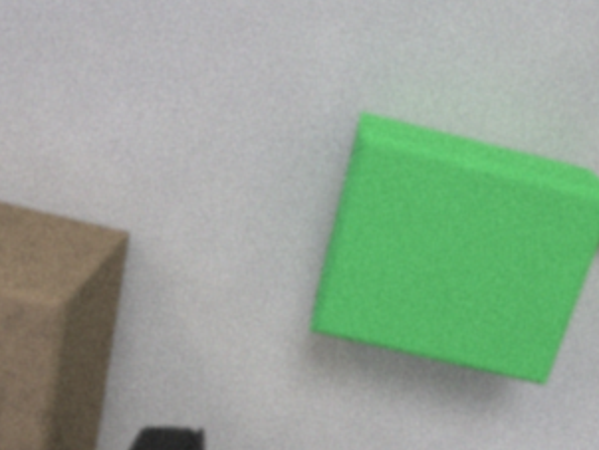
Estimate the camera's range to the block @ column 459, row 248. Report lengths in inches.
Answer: roughly 4.1 inches
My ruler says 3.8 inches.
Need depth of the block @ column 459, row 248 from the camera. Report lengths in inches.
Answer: 3.8 inches
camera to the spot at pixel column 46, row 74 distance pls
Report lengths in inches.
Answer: roughly 4.3 inches
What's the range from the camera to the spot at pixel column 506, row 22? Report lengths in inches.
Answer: roughly 4 inches
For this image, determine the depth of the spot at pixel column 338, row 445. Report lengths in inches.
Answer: roughly 4.9 inches
